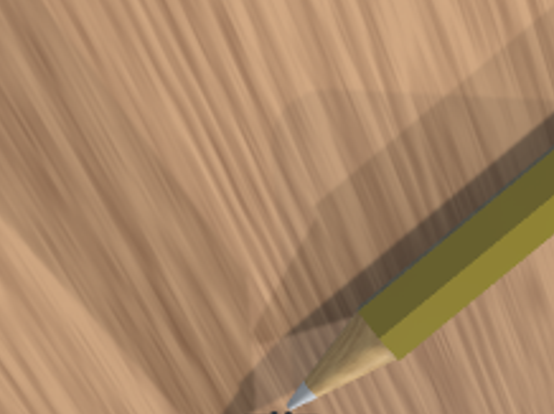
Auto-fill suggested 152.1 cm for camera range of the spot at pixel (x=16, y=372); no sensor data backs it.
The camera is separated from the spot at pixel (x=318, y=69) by 11.9 cm.
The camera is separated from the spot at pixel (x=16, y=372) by 12.4 cm.
